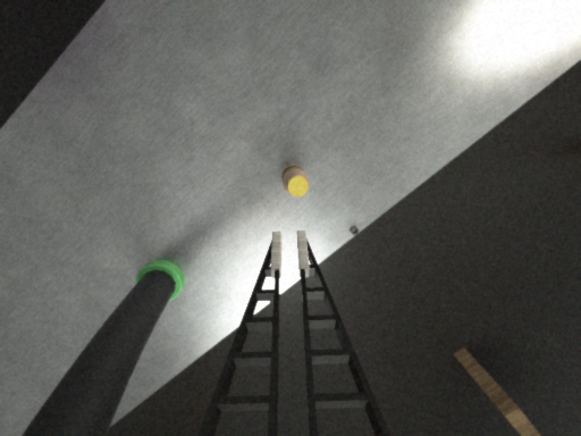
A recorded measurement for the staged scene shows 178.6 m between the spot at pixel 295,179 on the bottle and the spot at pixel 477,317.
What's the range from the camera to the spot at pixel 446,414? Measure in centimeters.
Approximately 181.1 centimetres.
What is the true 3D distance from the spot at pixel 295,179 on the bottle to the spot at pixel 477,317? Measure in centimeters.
It looks closer to 178.6 centimetres, so I'd double-check that 178.6 m.
